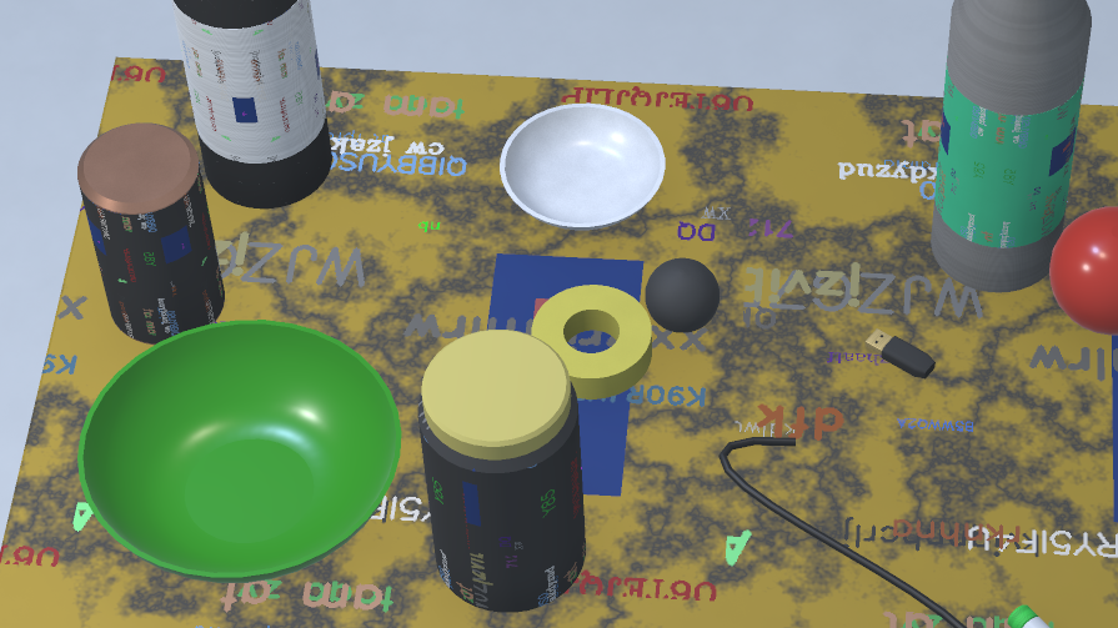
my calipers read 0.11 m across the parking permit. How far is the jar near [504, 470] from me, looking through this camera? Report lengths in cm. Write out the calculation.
Physical size ≈ 8.0 cm
Endpoints: (426, 480), (579, 461)
Size in the image = √((579 - 426)² + (480 - 461)²) = 154 px
Focal length ≈ 3150 px
Depth = focal length · physical size / size in the image = 3150 · 8.0 / 154 = 163.6 cm
